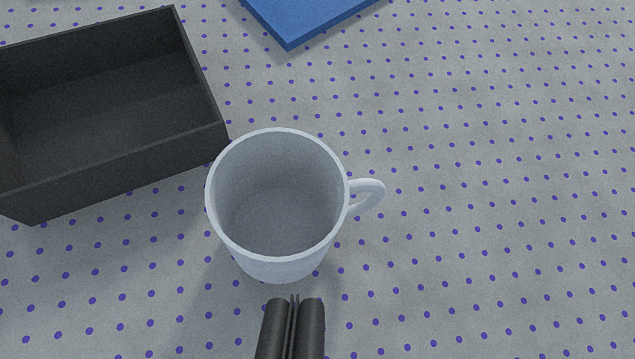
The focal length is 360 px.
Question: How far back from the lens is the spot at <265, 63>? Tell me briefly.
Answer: Depth: 385 millimetres.

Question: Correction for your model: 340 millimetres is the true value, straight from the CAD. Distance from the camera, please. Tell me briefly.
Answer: 340 millimetres from the camera.

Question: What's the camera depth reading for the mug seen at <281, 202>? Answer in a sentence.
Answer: The depth is 285 millimetres.

